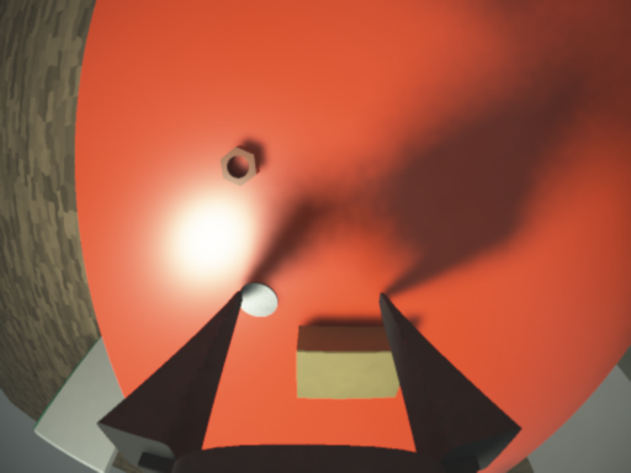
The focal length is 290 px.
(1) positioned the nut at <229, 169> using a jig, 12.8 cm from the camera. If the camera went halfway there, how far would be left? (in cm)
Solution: 6.4
